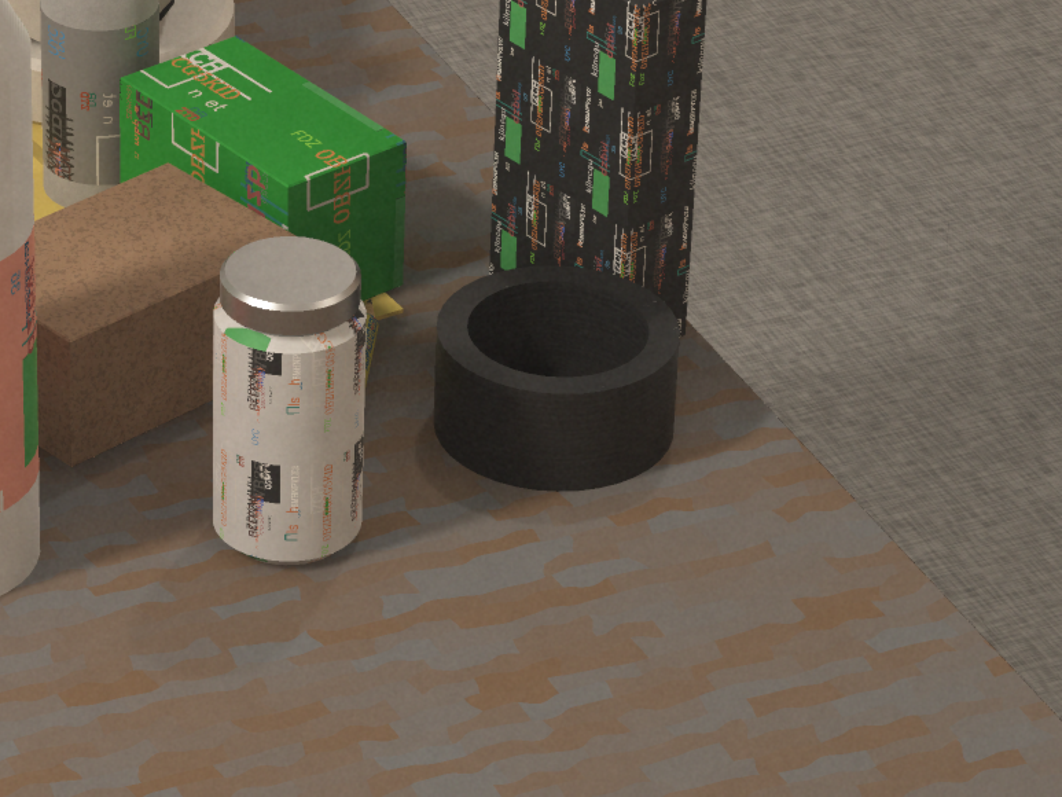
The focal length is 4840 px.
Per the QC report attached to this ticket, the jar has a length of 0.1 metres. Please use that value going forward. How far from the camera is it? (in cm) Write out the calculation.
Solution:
Actual size = 10.0 cm (from the question)
Endpoints: (289, 237), (289, 564)
Apparent size = 564 - 237 = 327 px
Distance = focal length · actual size / apparent size = 4840 · 10.0 / 327 = 148.0 cm
